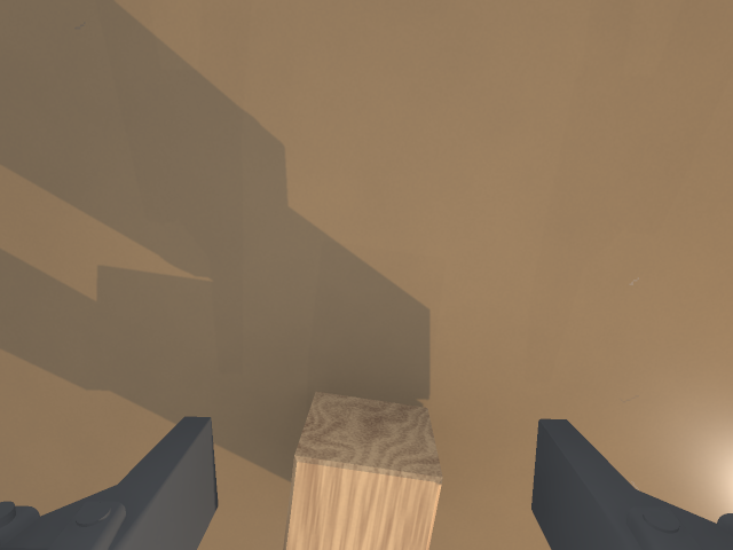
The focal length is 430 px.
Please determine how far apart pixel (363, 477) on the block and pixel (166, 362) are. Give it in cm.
That's roughly 6.5 centimetres.

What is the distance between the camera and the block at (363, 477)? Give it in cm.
I'd say 8.8 centimetres.

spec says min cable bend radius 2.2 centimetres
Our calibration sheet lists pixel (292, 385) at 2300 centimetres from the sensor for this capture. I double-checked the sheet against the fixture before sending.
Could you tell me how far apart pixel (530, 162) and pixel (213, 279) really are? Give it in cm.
The distance is about 8.6 centimetres.

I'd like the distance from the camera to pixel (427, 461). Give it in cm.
Approximately 9.3 centimetres.

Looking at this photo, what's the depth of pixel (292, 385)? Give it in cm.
2300 centimetres can't be right. It looks like about 11.9 centimetres.

